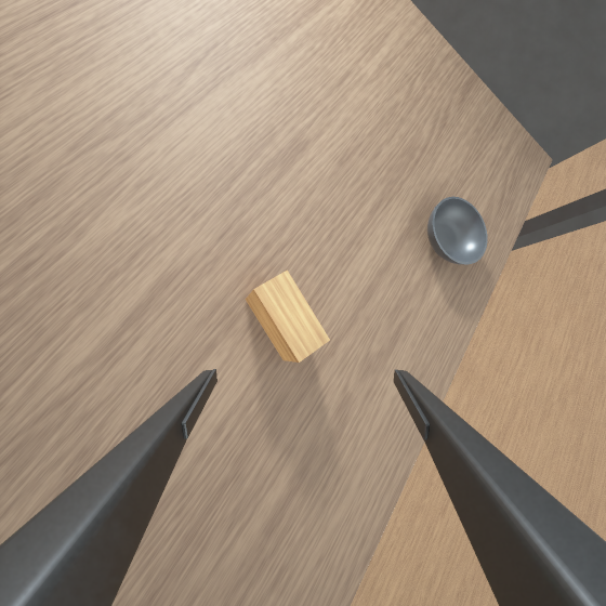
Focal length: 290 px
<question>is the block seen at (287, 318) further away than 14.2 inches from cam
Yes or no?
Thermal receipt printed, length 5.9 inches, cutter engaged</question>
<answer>no</answer>
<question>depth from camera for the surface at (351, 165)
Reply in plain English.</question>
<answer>Seen from the camera, the surface at (351, 165) lies at a depth of 14.8 inches.</answer>
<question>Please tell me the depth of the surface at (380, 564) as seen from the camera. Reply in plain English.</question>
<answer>The surface at (380, 564) is at a depth of 41.8 inches.</answer>
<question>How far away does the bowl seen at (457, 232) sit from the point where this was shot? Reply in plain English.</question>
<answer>The camera is separated from the bowl seen at (457, 232) by 16.3 inches.</answer>
